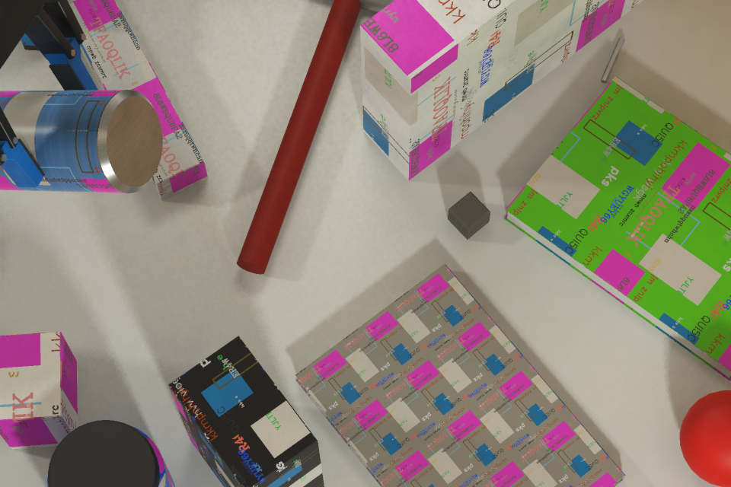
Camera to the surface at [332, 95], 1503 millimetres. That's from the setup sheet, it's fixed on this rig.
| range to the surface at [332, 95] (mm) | 1503 |
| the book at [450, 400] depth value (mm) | 1393 |
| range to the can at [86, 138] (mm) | 1083 |
